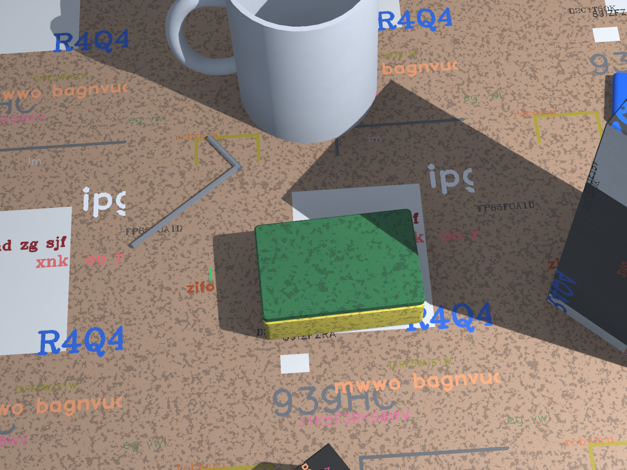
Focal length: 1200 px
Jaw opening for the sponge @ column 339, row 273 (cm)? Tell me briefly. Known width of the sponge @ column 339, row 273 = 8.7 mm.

About 8.7 centimetres, going by the photo. Is 8.7 mm a typo?

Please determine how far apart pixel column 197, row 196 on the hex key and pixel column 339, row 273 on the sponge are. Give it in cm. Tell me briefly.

My estimate is 10.9 centimetres.

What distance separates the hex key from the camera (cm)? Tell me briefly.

It's roughly 70.1 centimetres from the lens.

